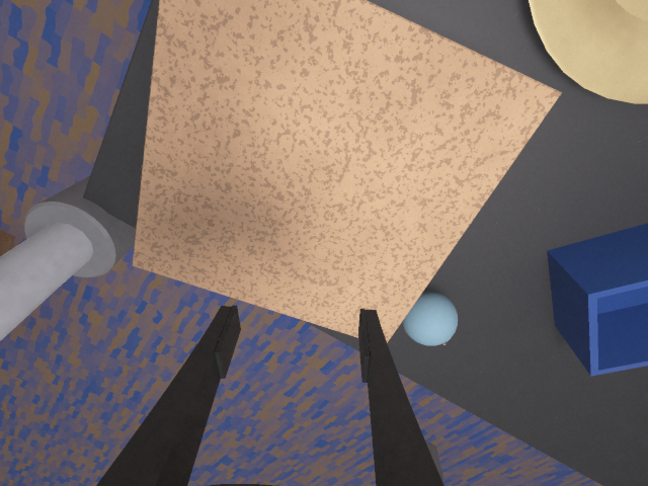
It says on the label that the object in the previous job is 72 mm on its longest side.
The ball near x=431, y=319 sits 331 mm from the camera.
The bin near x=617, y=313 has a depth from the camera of 368 mm.
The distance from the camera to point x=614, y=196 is 310 mm.
